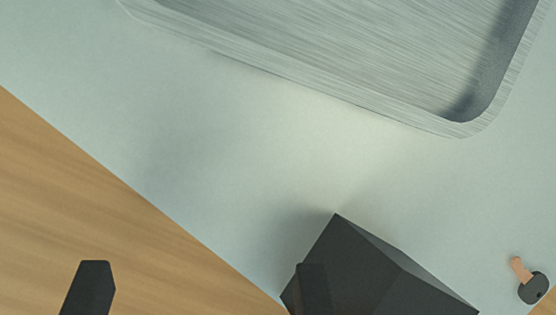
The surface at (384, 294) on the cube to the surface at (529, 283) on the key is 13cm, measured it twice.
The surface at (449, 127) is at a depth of 15.5cm.
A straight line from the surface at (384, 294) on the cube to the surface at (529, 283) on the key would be 13cm long.
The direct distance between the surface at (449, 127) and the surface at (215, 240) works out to 9.5cm.
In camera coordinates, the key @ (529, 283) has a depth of 21.7cm.
